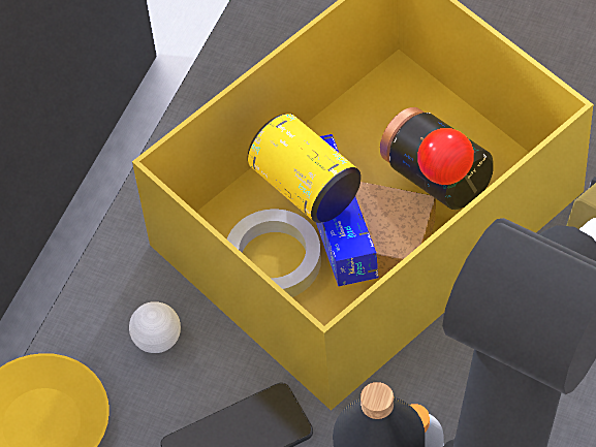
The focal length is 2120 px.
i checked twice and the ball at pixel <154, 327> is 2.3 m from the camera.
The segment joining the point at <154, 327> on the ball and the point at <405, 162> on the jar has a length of 0.33 m.
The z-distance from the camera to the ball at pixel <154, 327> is 2.3 m.
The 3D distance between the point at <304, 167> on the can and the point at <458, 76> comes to 0.29 m.
